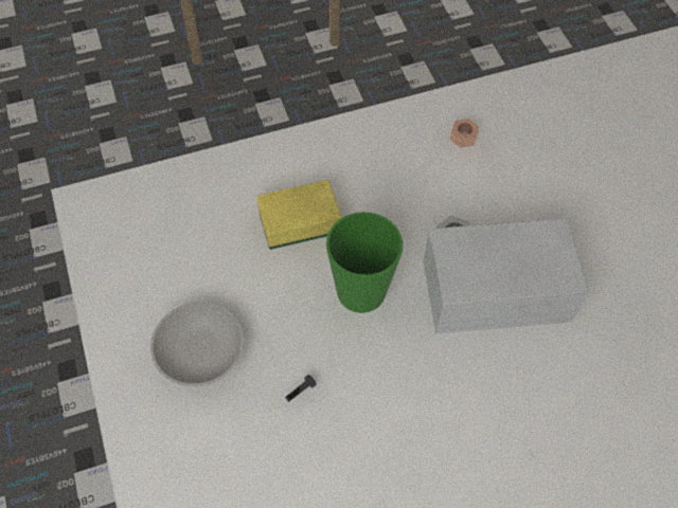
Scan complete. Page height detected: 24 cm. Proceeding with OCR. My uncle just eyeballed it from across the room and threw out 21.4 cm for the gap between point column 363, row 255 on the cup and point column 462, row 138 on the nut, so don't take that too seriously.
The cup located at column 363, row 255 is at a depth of 93.7 cm.
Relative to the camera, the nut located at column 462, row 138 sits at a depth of 104.7 cm.
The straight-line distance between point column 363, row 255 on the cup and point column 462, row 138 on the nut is 22.6 cm.
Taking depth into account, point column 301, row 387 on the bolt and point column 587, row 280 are 35.9 cm apart.
